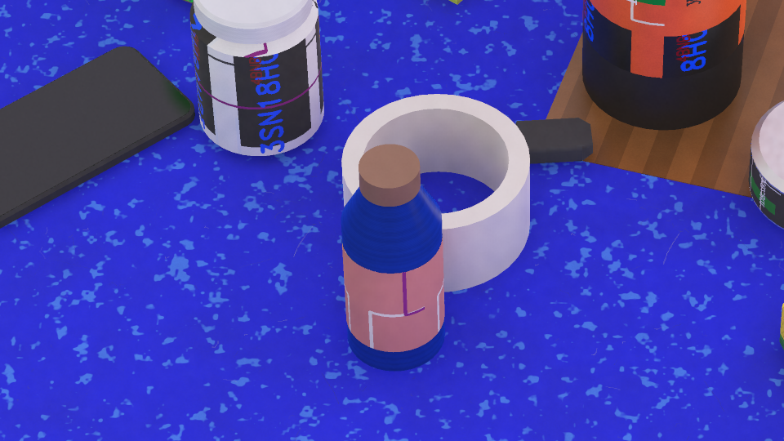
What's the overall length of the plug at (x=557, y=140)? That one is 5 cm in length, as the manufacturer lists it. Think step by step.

Physical size = 5.0 cm (as stated)
No estimate is needed, so the answer is 5.0 cm.
